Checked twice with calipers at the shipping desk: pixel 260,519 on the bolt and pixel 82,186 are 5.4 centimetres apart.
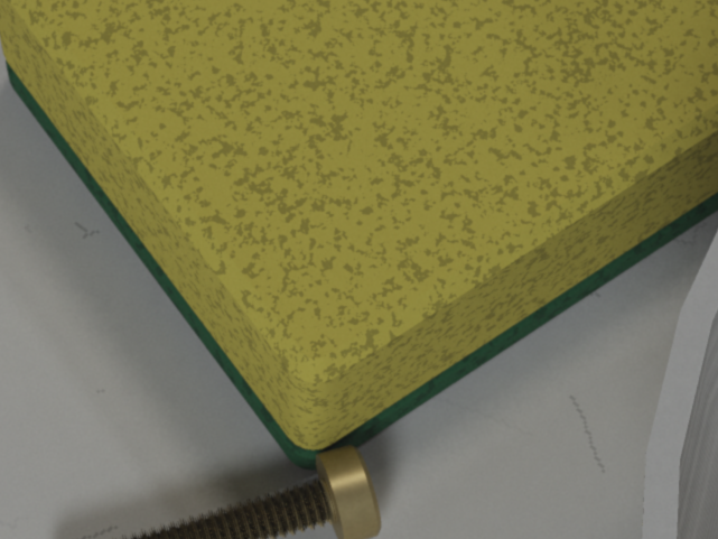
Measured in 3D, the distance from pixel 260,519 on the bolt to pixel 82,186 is 5.4 centimetres.
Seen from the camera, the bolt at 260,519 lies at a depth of 25.6 centimetres.
